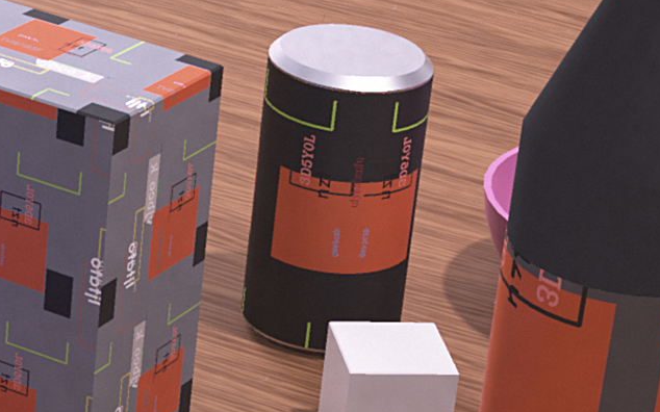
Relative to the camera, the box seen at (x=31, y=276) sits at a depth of 90.1 cm.
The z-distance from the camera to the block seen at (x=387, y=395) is 100.9 cm.
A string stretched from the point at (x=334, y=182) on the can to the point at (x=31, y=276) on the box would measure 19.8 cm.
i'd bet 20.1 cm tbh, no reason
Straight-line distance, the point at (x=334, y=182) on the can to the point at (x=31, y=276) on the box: 19.8 cm.
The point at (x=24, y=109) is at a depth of 88.1 cm.
